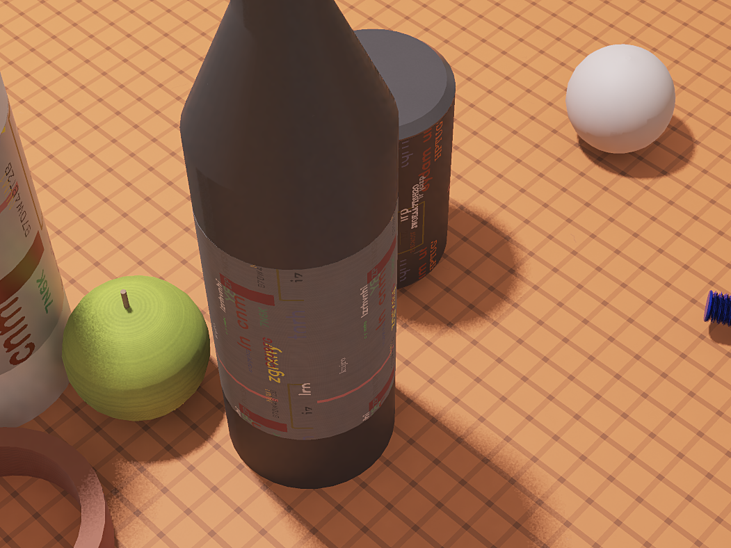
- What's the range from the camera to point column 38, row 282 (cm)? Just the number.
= 55.8
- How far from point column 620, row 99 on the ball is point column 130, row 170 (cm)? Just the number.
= 25.8
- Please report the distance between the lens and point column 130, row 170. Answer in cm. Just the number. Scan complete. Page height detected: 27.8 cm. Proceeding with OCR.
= 70.1
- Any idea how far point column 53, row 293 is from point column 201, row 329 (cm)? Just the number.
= 6.6
